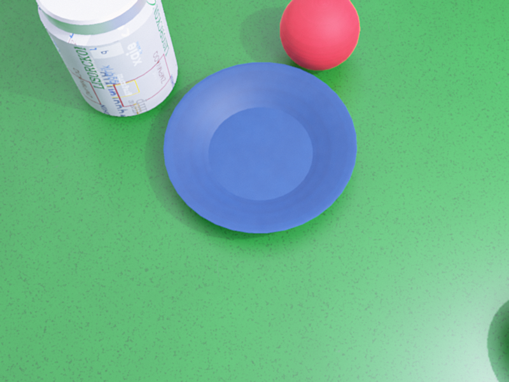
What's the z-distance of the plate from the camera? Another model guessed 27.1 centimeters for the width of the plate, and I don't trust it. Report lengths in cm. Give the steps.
True size ≈ 15.2 cm
Edge pixels: (163, 147), (356, 147)
Size in the image = 356 - 163 = 193 px
Focal length ≈ 580 px
Depth = focal length × true size / size in the image = 580 × 15.2 / 193 = 45.7 cm
